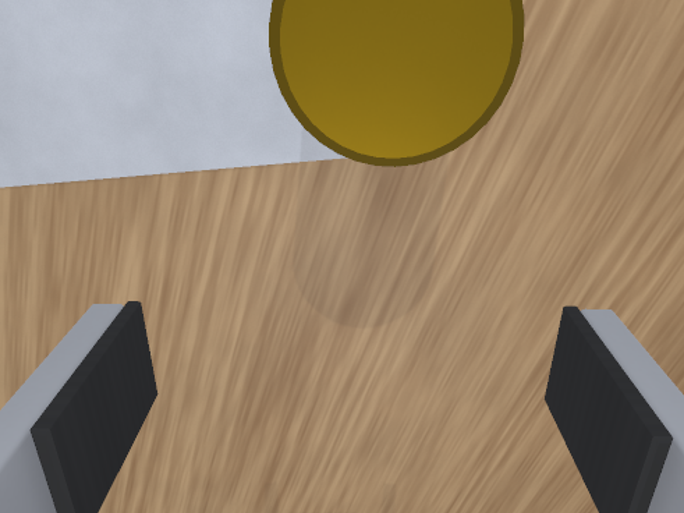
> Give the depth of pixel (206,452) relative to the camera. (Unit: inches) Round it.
It's 15in away.
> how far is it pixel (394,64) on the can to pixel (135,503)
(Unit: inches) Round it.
Approximately 16in.
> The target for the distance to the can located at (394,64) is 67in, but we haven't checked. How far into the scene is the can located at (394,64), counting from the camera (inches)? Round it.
The camera is 6in from the can located at (394,64).
